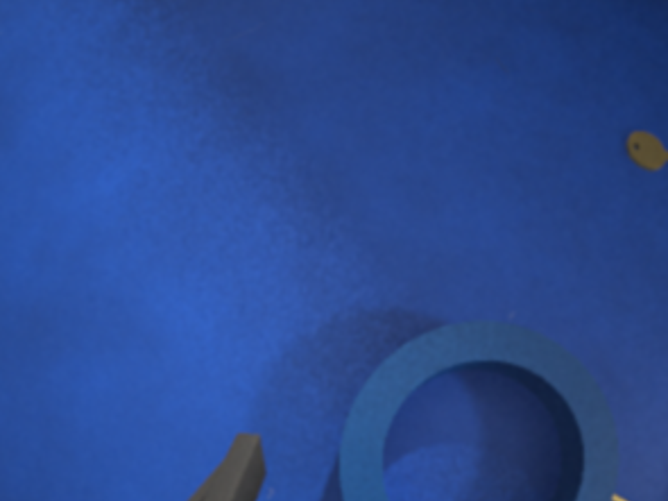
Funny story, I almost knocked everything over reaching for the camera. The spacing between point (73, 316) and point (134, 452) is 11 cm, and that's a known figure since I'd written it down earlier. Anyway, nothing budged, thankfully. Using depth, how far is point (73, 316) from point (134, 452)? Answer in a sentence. The distance from point (73, 316) to point (134, 452) is 11 cm.
